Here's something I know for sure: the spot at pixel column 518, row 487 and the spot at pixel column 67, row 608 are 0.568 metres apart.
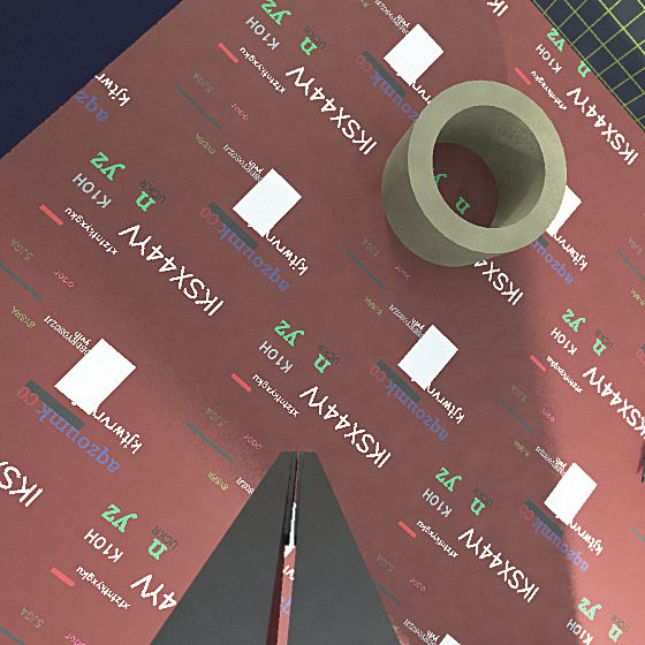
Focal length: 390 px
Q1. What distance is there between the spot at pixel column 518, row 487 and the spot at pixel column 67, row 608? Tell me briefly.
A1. I'll go with the given 0.568 metres.

